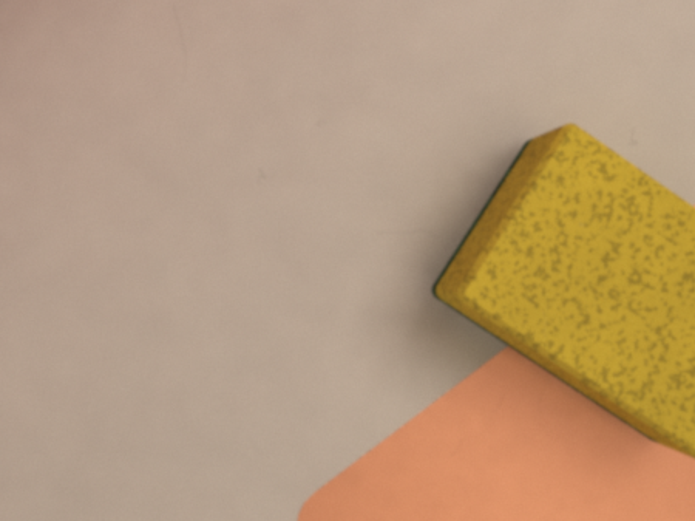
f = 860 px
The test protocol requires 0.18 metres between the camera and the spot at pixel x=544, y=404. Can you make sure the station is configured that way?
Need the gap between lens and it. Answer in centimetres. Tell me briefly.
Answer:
33.6 cm from the camera.
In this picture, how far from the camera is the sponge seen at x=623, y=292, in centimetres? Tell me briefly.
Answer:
Roughly 29.8 cm from the viewpoint.
